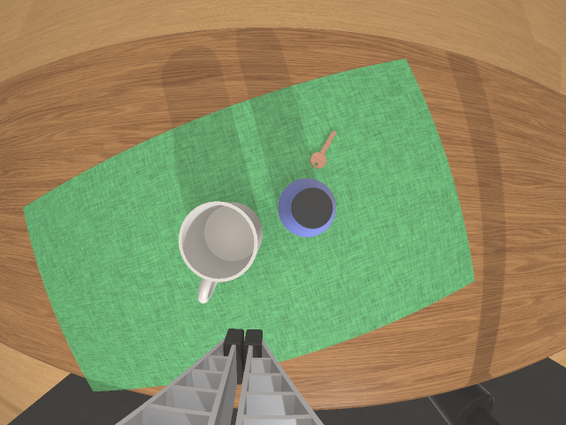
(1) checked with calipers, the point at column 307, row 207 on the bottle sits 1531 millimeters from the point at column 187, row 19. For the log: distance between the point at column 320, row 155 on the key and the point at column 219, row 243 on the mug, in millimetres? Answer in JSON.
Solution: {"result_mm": 174}
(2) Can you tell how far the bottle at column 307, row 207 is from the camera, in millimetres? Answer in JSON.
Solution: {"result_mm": 234}
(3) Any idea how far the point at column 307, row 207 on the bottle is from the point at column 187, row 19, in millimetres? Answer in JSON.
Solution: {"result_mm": 1531}
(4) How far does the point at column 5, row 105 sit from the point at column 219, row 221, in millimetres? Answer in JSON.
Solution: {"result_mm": 536}
